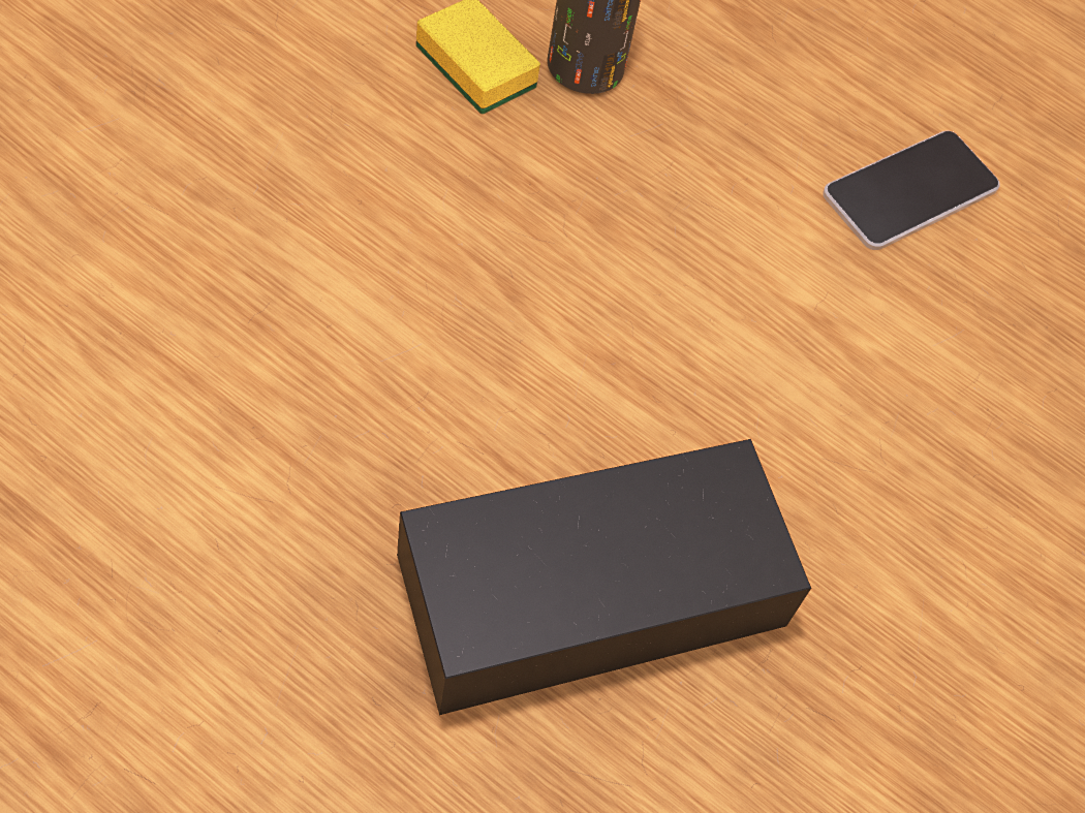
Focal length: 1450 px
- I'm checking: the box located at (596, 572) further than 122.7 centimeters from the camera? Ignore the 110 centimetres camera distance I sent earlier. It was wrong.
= No.
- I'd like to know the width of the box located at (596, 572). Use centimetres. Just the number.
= 12.9
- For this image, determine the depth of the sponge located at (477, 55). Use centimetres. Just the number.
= 117.7
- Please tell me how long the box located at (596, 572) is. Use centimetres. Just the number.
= 24.9
